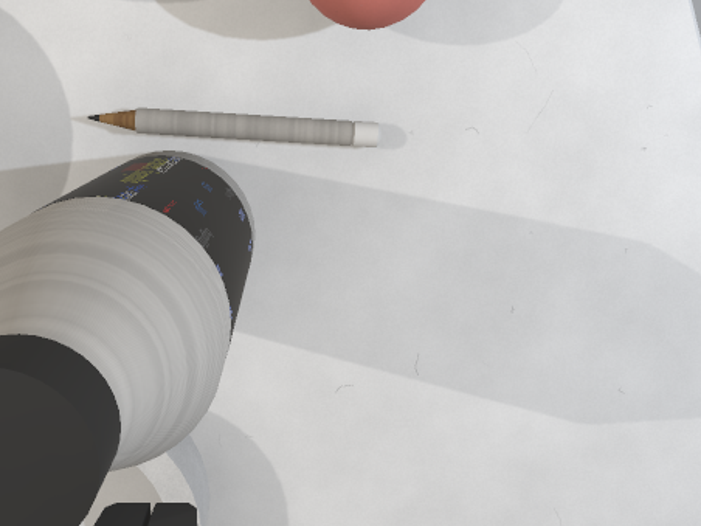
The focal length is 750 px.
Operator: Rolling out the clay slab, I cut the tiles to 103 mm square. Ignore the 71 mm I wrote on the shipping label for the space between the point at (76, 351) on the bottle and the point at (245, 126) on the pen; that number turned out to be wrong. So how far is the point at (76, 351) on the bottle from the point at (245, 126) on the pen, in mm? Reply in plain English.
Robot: Straight-line distance, the point at (76, 351) on the bottle to the point at (245, 126) on the pen: 132 mm.
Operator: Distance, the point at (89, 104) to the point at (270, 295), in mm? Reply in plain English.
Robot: Measured in 3D, the distance from the point at (89, 104) to the point at (270, 295) is 87 mm.
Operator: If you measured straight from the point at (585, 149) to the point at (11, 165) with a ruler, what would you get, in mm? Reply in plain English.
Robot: The point at (585, 149) and the point at (11, 165) are 191 mm apart.
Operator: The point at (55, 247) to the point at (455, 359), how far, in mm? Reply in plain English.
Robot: As the crow flies, the point at (55, 247) to the point at (455, 359) is 168 mm.
